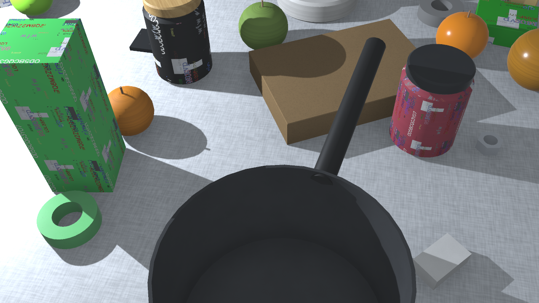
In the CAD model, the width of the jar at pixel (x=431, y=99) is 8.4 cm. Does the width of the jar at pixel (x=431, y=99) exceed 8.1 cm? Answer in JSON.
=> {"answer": true}
